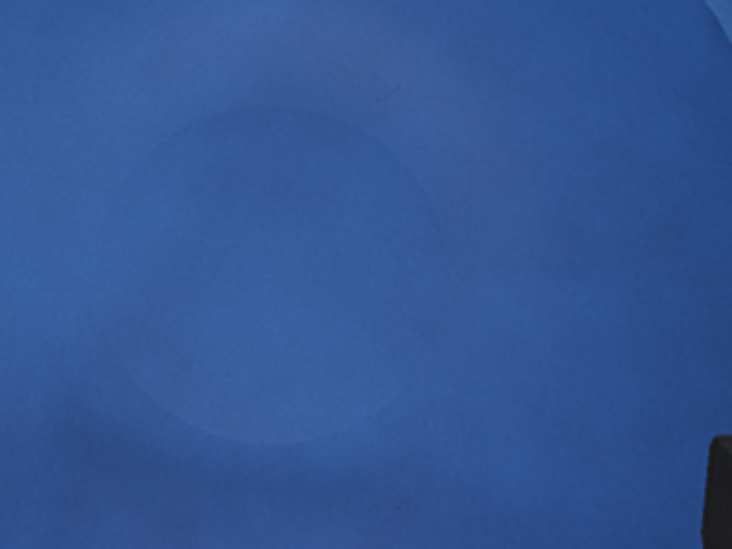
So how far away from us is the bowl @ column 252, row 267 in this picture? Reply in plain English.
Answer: About 194 mm.
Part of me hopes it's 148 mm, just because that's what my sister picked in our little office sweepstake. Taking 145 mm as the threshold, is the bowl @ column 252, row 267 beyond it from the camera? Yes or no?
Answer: yes
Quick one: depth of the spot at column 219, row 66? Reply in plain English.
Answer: The camera is 183 mm from the spot at column 219, row 66.
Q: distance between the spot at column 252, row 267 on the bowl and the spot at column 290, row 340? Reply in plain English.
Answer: Looks like 17 mm.
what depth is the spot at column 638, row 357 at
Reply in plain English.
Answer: 185 mm, roughly.
